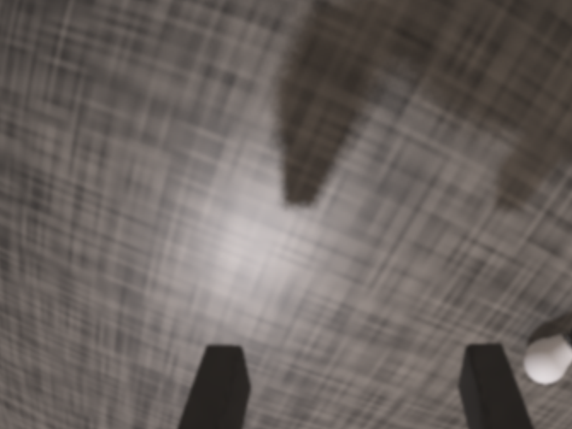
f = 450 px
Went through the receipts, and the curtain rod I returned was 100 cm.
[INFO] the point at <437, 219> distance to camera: 16 cm
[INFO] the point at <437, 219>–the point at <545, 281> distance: 6 cm
